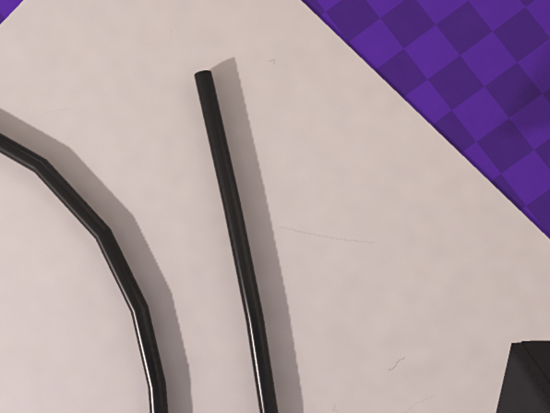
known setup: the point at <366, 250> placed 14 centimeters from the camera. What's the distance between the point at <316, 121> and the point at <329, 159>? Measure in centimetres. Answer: 1.2 centimeters
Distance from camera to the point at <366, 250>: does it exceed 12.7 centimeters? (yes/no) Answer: yes
